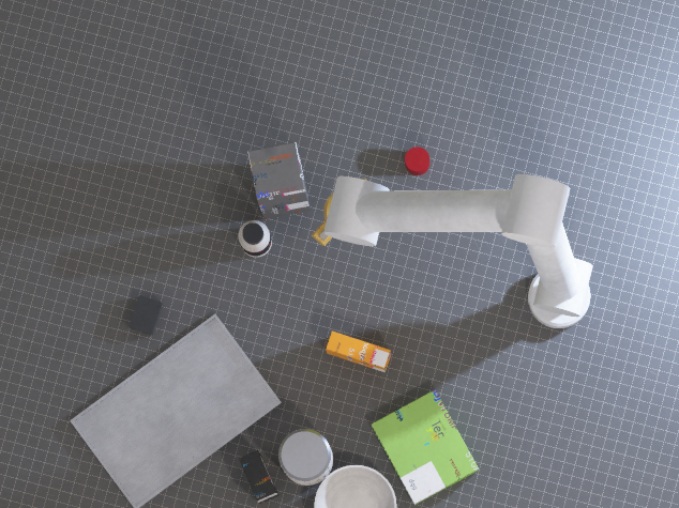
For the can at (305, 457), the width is 0.08 meters.
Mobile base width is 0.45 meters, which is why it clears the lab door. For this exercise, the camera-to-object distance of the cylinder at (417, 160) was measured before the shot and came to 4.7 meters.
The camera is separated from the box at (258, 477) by 4.61 meters.
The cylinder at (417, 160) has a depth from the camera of 4.7 meters.
